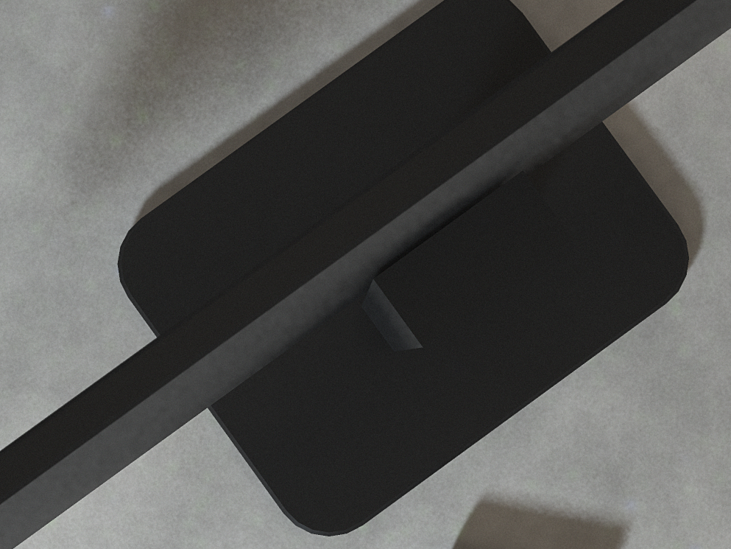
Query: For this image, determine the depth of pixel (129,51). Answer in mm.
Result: 809
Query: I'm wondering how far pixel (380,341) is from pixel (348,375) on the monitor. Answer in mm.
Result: 21
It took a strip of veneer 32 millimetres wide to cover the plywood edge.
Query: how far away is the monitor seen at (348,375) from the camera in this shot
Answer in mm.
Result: 793
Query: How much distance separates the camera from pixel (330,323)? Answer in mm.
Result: 794
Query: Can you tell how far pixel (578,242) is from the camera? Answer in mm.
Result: 798
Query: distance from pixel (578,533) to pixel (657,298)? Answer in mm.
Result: 112
